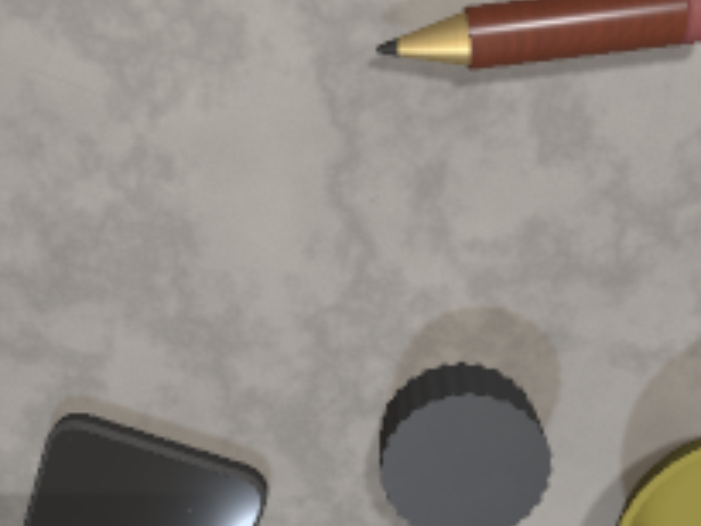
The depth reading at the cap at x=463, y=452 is 0.243 m.
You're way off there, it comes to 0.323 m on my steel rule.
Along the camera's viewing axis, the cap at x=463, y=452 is 0.323 m out.
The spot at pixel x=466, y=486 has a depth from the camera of 0.328 m.
